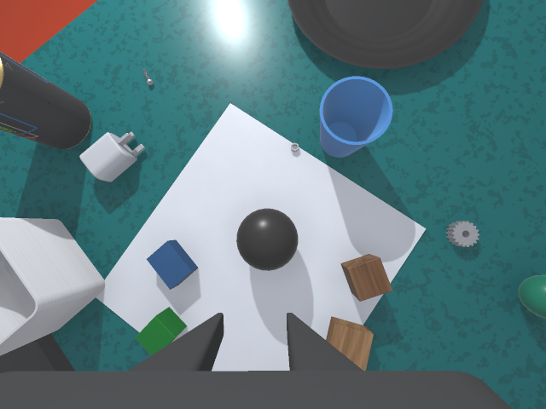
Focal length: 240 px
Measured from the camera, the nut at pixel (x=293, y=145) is 12 inches away.
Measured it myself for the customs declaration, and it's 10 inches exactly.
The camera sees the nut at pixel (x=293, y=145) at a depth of 10 inches.
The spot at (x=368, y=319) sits 9.4 inches from the camera.
